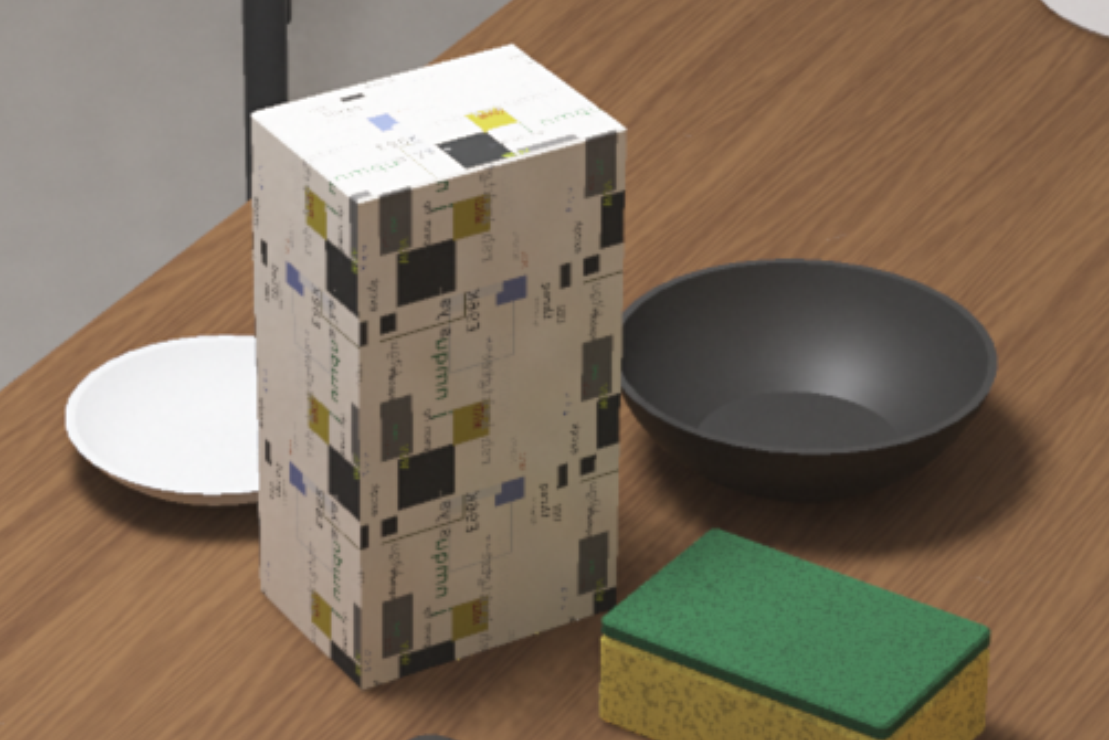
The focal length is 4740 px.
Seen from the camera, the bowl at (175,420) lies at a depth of 5.3 ft.
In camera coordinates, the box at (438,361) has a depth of 4.7 ft.
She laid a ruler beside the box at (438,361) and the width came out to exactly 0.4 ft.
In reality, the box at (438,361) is 0.4 ft wide.
